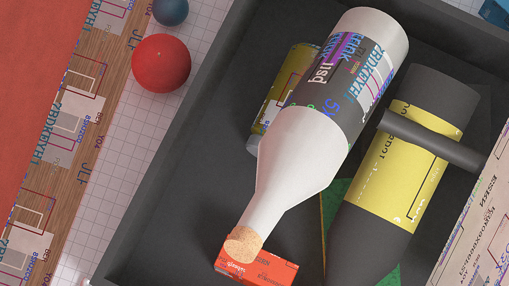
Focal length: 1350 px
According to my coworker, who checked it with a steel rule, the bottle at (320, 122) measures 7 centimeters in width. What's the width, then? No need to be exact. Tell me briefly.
The answer is 7 centimeters.
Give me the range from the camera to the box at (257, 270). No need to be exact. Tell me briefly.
Depth: 125 centimeters.
